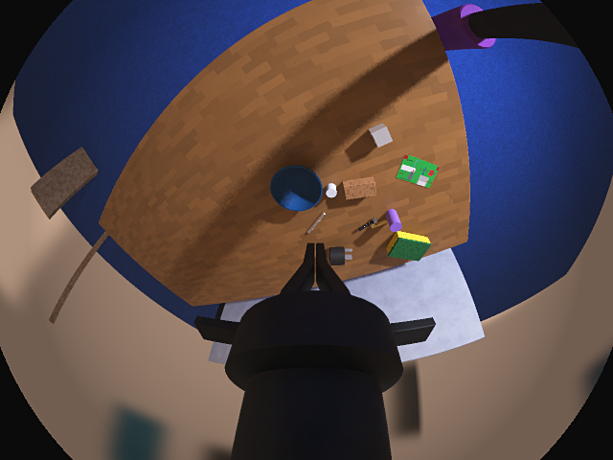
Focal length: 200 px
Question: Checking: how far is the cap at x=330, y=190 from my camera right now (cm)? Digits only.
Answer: 38.5

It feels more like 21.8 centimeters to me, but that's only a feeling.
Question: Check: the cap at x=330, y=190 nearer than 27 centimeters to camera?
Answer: no

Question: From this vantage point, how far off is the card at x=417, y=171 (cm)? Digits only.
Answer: 35.7

